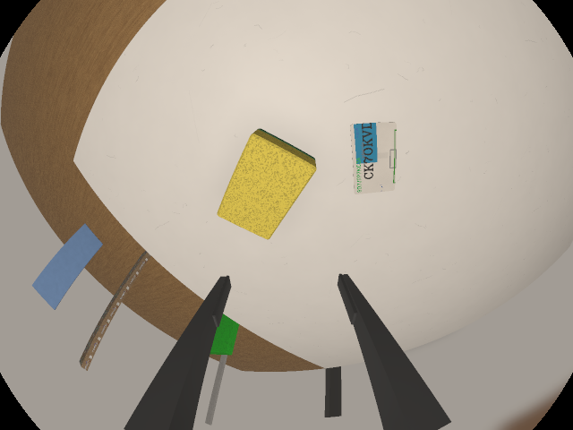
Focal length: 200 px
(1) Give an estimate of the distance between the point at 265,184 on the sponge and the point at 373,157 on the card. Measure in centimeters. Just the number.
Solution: 12.5
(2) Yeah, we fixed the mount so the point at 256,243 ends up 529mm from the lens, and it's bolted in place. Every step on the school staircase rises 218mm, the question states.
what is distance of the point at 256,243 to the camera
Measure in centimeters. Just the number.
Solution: 52.9
